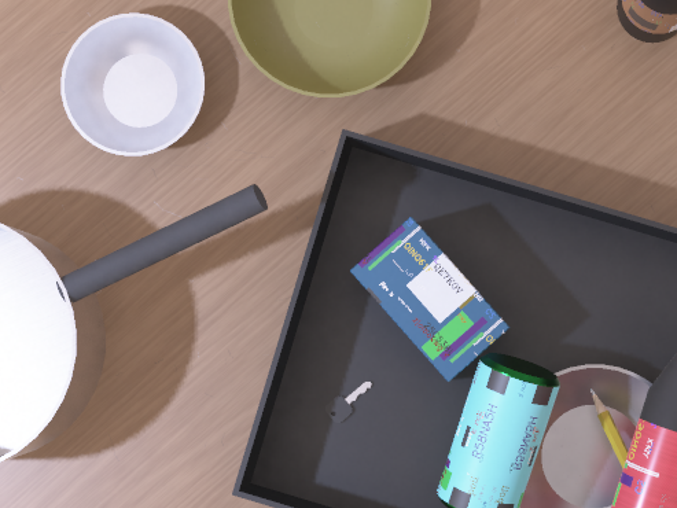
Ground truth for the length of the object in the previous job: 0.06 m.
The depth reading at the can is 1.23 m.
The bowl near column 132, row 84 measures 0.12 m across.
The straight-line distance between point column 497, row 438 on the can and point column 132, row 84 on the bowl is 0.43 m.
